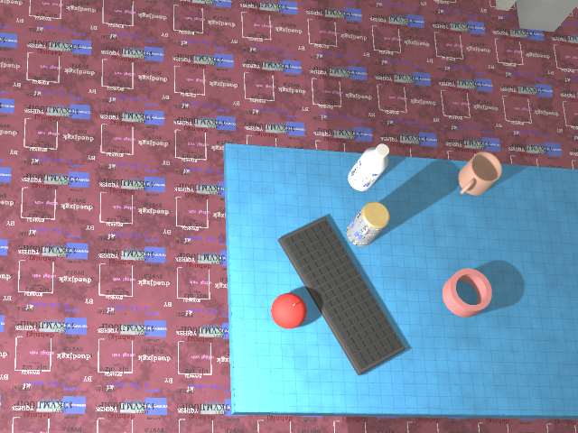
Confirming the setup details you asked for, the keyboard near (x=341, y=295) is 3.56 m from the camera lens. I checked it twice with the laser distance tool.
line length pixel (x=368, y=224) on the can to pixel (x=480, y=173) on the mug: 0.56 m
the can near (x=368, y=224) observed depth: 3.52 m
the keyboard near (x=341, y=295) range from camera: 3.56 m
